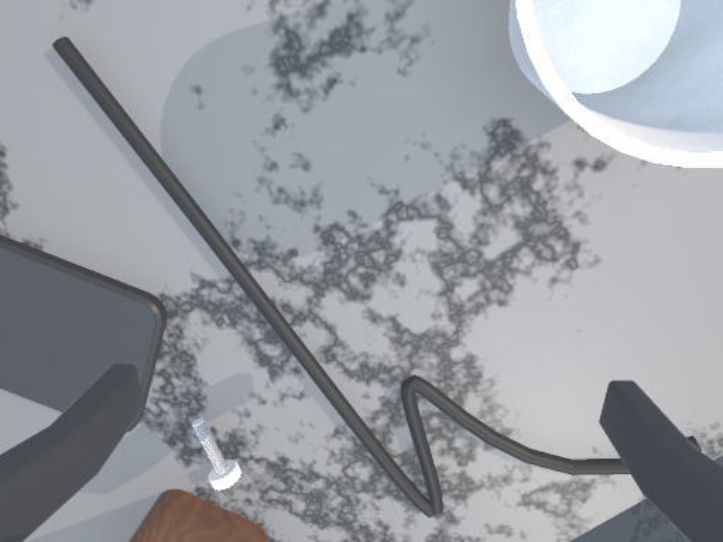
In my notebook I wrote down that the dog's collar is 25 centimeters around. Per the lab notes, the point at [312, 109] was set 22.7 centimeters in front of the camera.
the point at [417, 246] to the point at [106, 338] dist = 17.1 centimeters
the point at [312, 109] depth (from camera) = 22.7 centimeters
